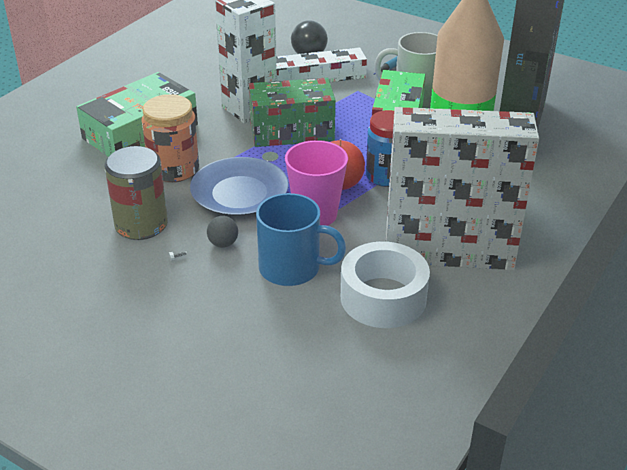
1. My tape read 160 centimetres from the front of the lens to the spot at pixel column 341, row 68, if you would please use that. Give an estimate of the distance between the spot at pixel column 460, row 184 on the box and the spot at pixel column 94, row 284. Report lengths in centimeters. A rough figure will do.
I get 49 centimetres.
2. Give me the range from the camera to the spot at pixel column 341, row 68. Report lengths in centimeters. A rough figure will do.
It's 160 centimetres away.
